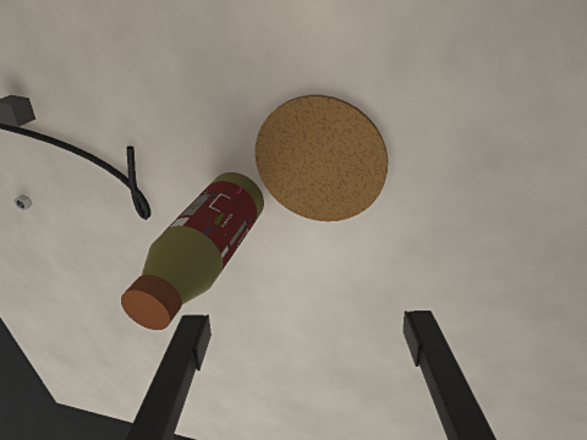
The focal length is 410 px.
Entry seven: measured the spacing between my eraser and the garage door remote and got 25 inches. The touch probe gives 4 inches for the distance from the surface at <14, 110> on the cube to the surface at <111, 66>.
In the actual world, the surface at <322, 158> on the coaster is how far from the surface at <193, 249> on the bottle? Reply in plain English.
It comes to 4 inches.
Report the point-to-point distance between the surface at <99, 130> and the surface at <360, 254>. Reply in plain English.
10 inches
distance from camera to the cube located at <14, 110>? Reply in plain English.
14 inches from the camera.
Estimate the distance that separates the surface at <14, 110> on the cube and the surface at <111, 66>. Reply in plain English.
I'll go with the given 4 inches.
